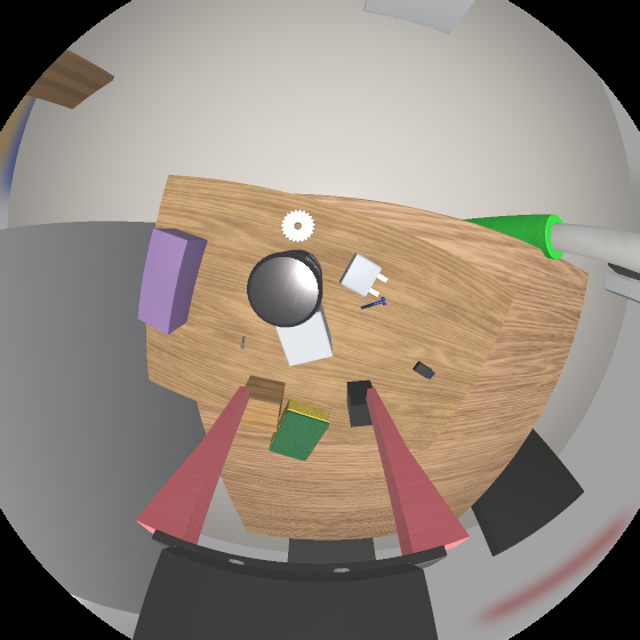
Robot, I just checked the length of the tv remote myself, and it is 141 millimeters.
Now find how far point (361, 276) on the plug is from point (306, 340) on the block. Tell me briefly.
Around 105 millimeters.

